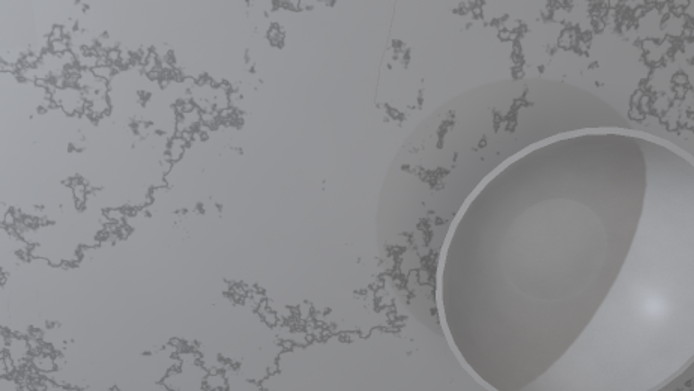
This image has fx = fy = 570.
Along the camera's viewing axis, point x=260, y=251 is 30.4 centimeters out.
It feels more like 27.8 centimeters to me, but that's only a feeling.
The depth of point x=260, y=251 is 30.4 centimeters.
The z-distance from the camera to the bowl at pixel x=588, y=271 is 30.2 centimeters.
